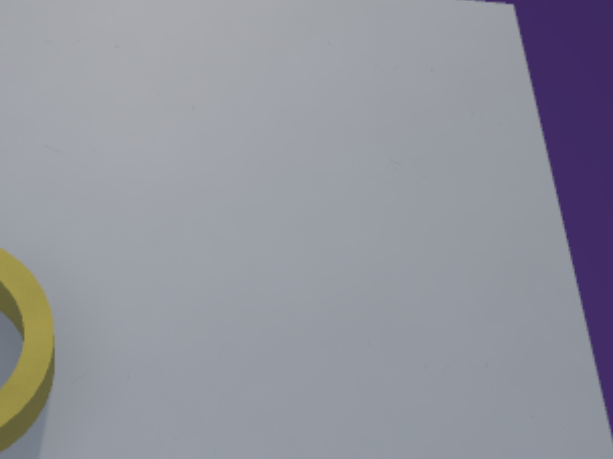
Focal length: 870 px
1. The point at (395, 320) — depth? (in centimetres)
Looks like 50.7 centimetres.
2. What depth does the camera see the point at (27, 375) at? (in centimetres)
Depth: 39.5 centimetres.
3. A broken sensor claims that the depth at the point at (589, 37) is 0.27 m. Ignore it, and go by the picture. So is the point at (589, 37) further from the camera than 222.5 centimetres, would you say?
nope
